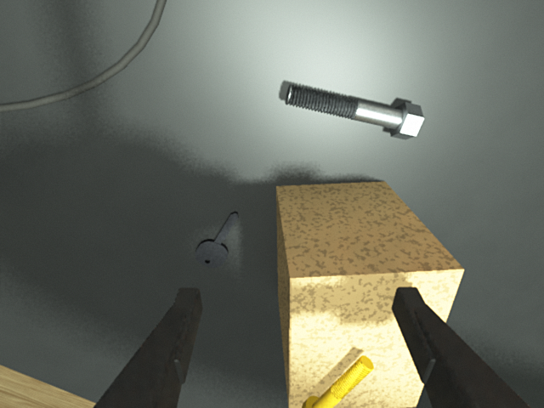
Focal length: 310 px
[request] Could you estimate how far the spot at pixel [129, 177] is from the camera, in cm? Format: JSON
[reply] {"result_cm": 20.9}
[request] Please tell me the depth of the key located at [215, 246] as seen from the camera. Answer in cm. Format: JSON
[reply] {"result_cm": 23.5}
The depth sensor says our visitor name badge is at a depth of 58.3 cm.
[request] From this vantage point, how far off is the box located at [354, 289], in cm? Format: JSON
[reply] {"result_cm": 13.8}
